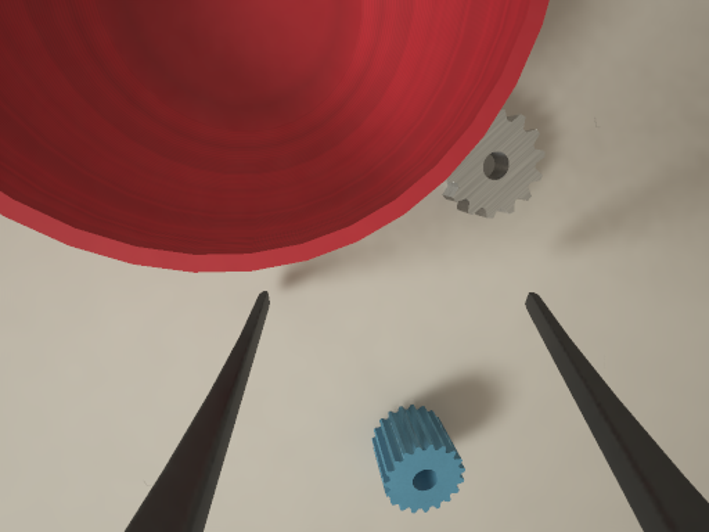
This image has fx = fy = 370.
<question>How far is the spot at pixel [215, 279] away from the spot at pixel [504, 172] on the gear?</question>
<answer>0.083 meters</answer>
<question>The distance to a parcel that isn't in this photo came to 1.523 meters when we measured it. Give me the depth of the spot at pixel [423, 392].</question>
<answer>0.122 meters</answer>
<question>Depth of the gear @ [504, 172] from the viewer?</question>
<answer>0.099 meters</answer>
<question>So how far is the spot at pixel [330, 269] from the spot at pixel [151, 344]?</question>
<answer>0.054 meters</answer>
